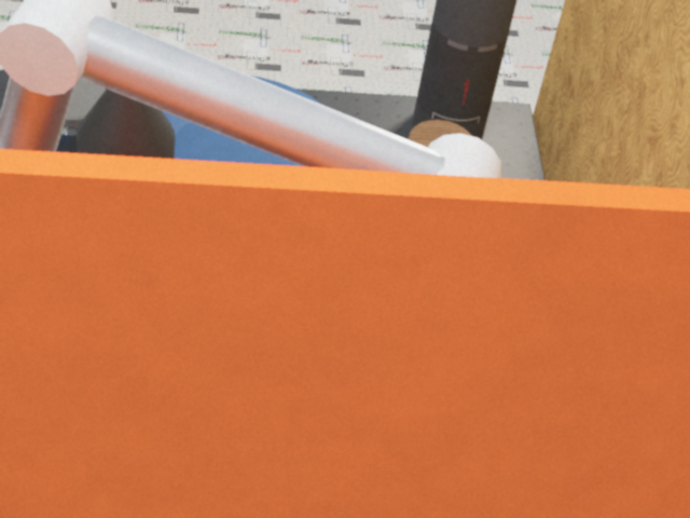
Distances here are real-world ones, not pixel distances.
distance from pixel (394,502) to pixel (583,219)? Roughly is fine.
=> 13in
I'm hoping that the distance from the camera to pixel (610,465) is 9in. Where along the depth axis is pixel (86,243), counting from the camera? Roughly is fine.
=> 33in
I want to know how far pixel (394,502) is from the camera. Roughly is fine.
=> 41in
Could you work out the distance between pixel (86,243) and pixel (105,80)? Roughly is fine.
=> 8in
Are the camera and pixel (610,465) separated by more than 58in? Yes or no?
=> no
